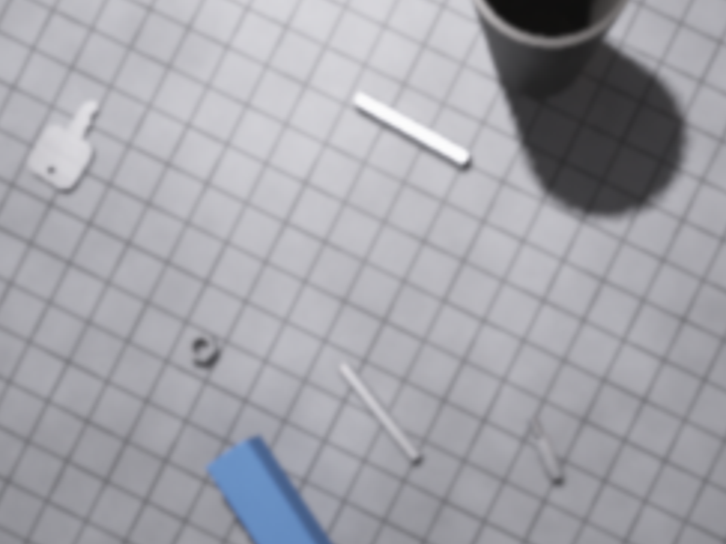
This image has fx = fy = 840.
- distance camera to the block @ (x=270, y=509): 15.6in
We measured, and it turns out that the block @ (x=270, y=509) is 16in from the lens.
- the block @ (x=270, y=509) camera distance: 16in
